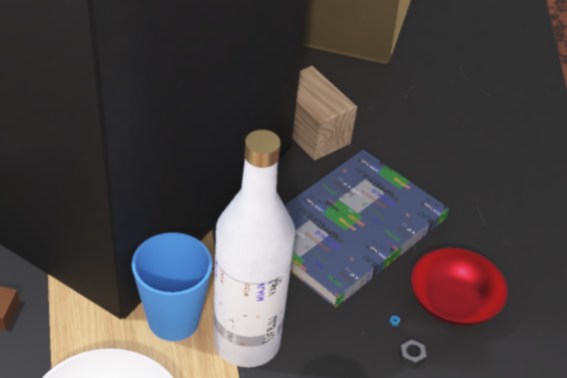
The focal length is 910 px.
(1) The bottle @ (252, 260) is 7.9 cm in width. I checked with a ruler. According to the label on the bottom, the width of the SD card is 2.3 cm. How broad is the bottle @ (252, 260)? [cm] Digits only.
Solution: 7.9
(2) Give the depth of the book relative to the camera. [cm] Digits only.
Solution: 121.1
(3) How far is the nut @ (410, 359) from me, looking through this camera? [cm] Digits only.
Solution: 108.7
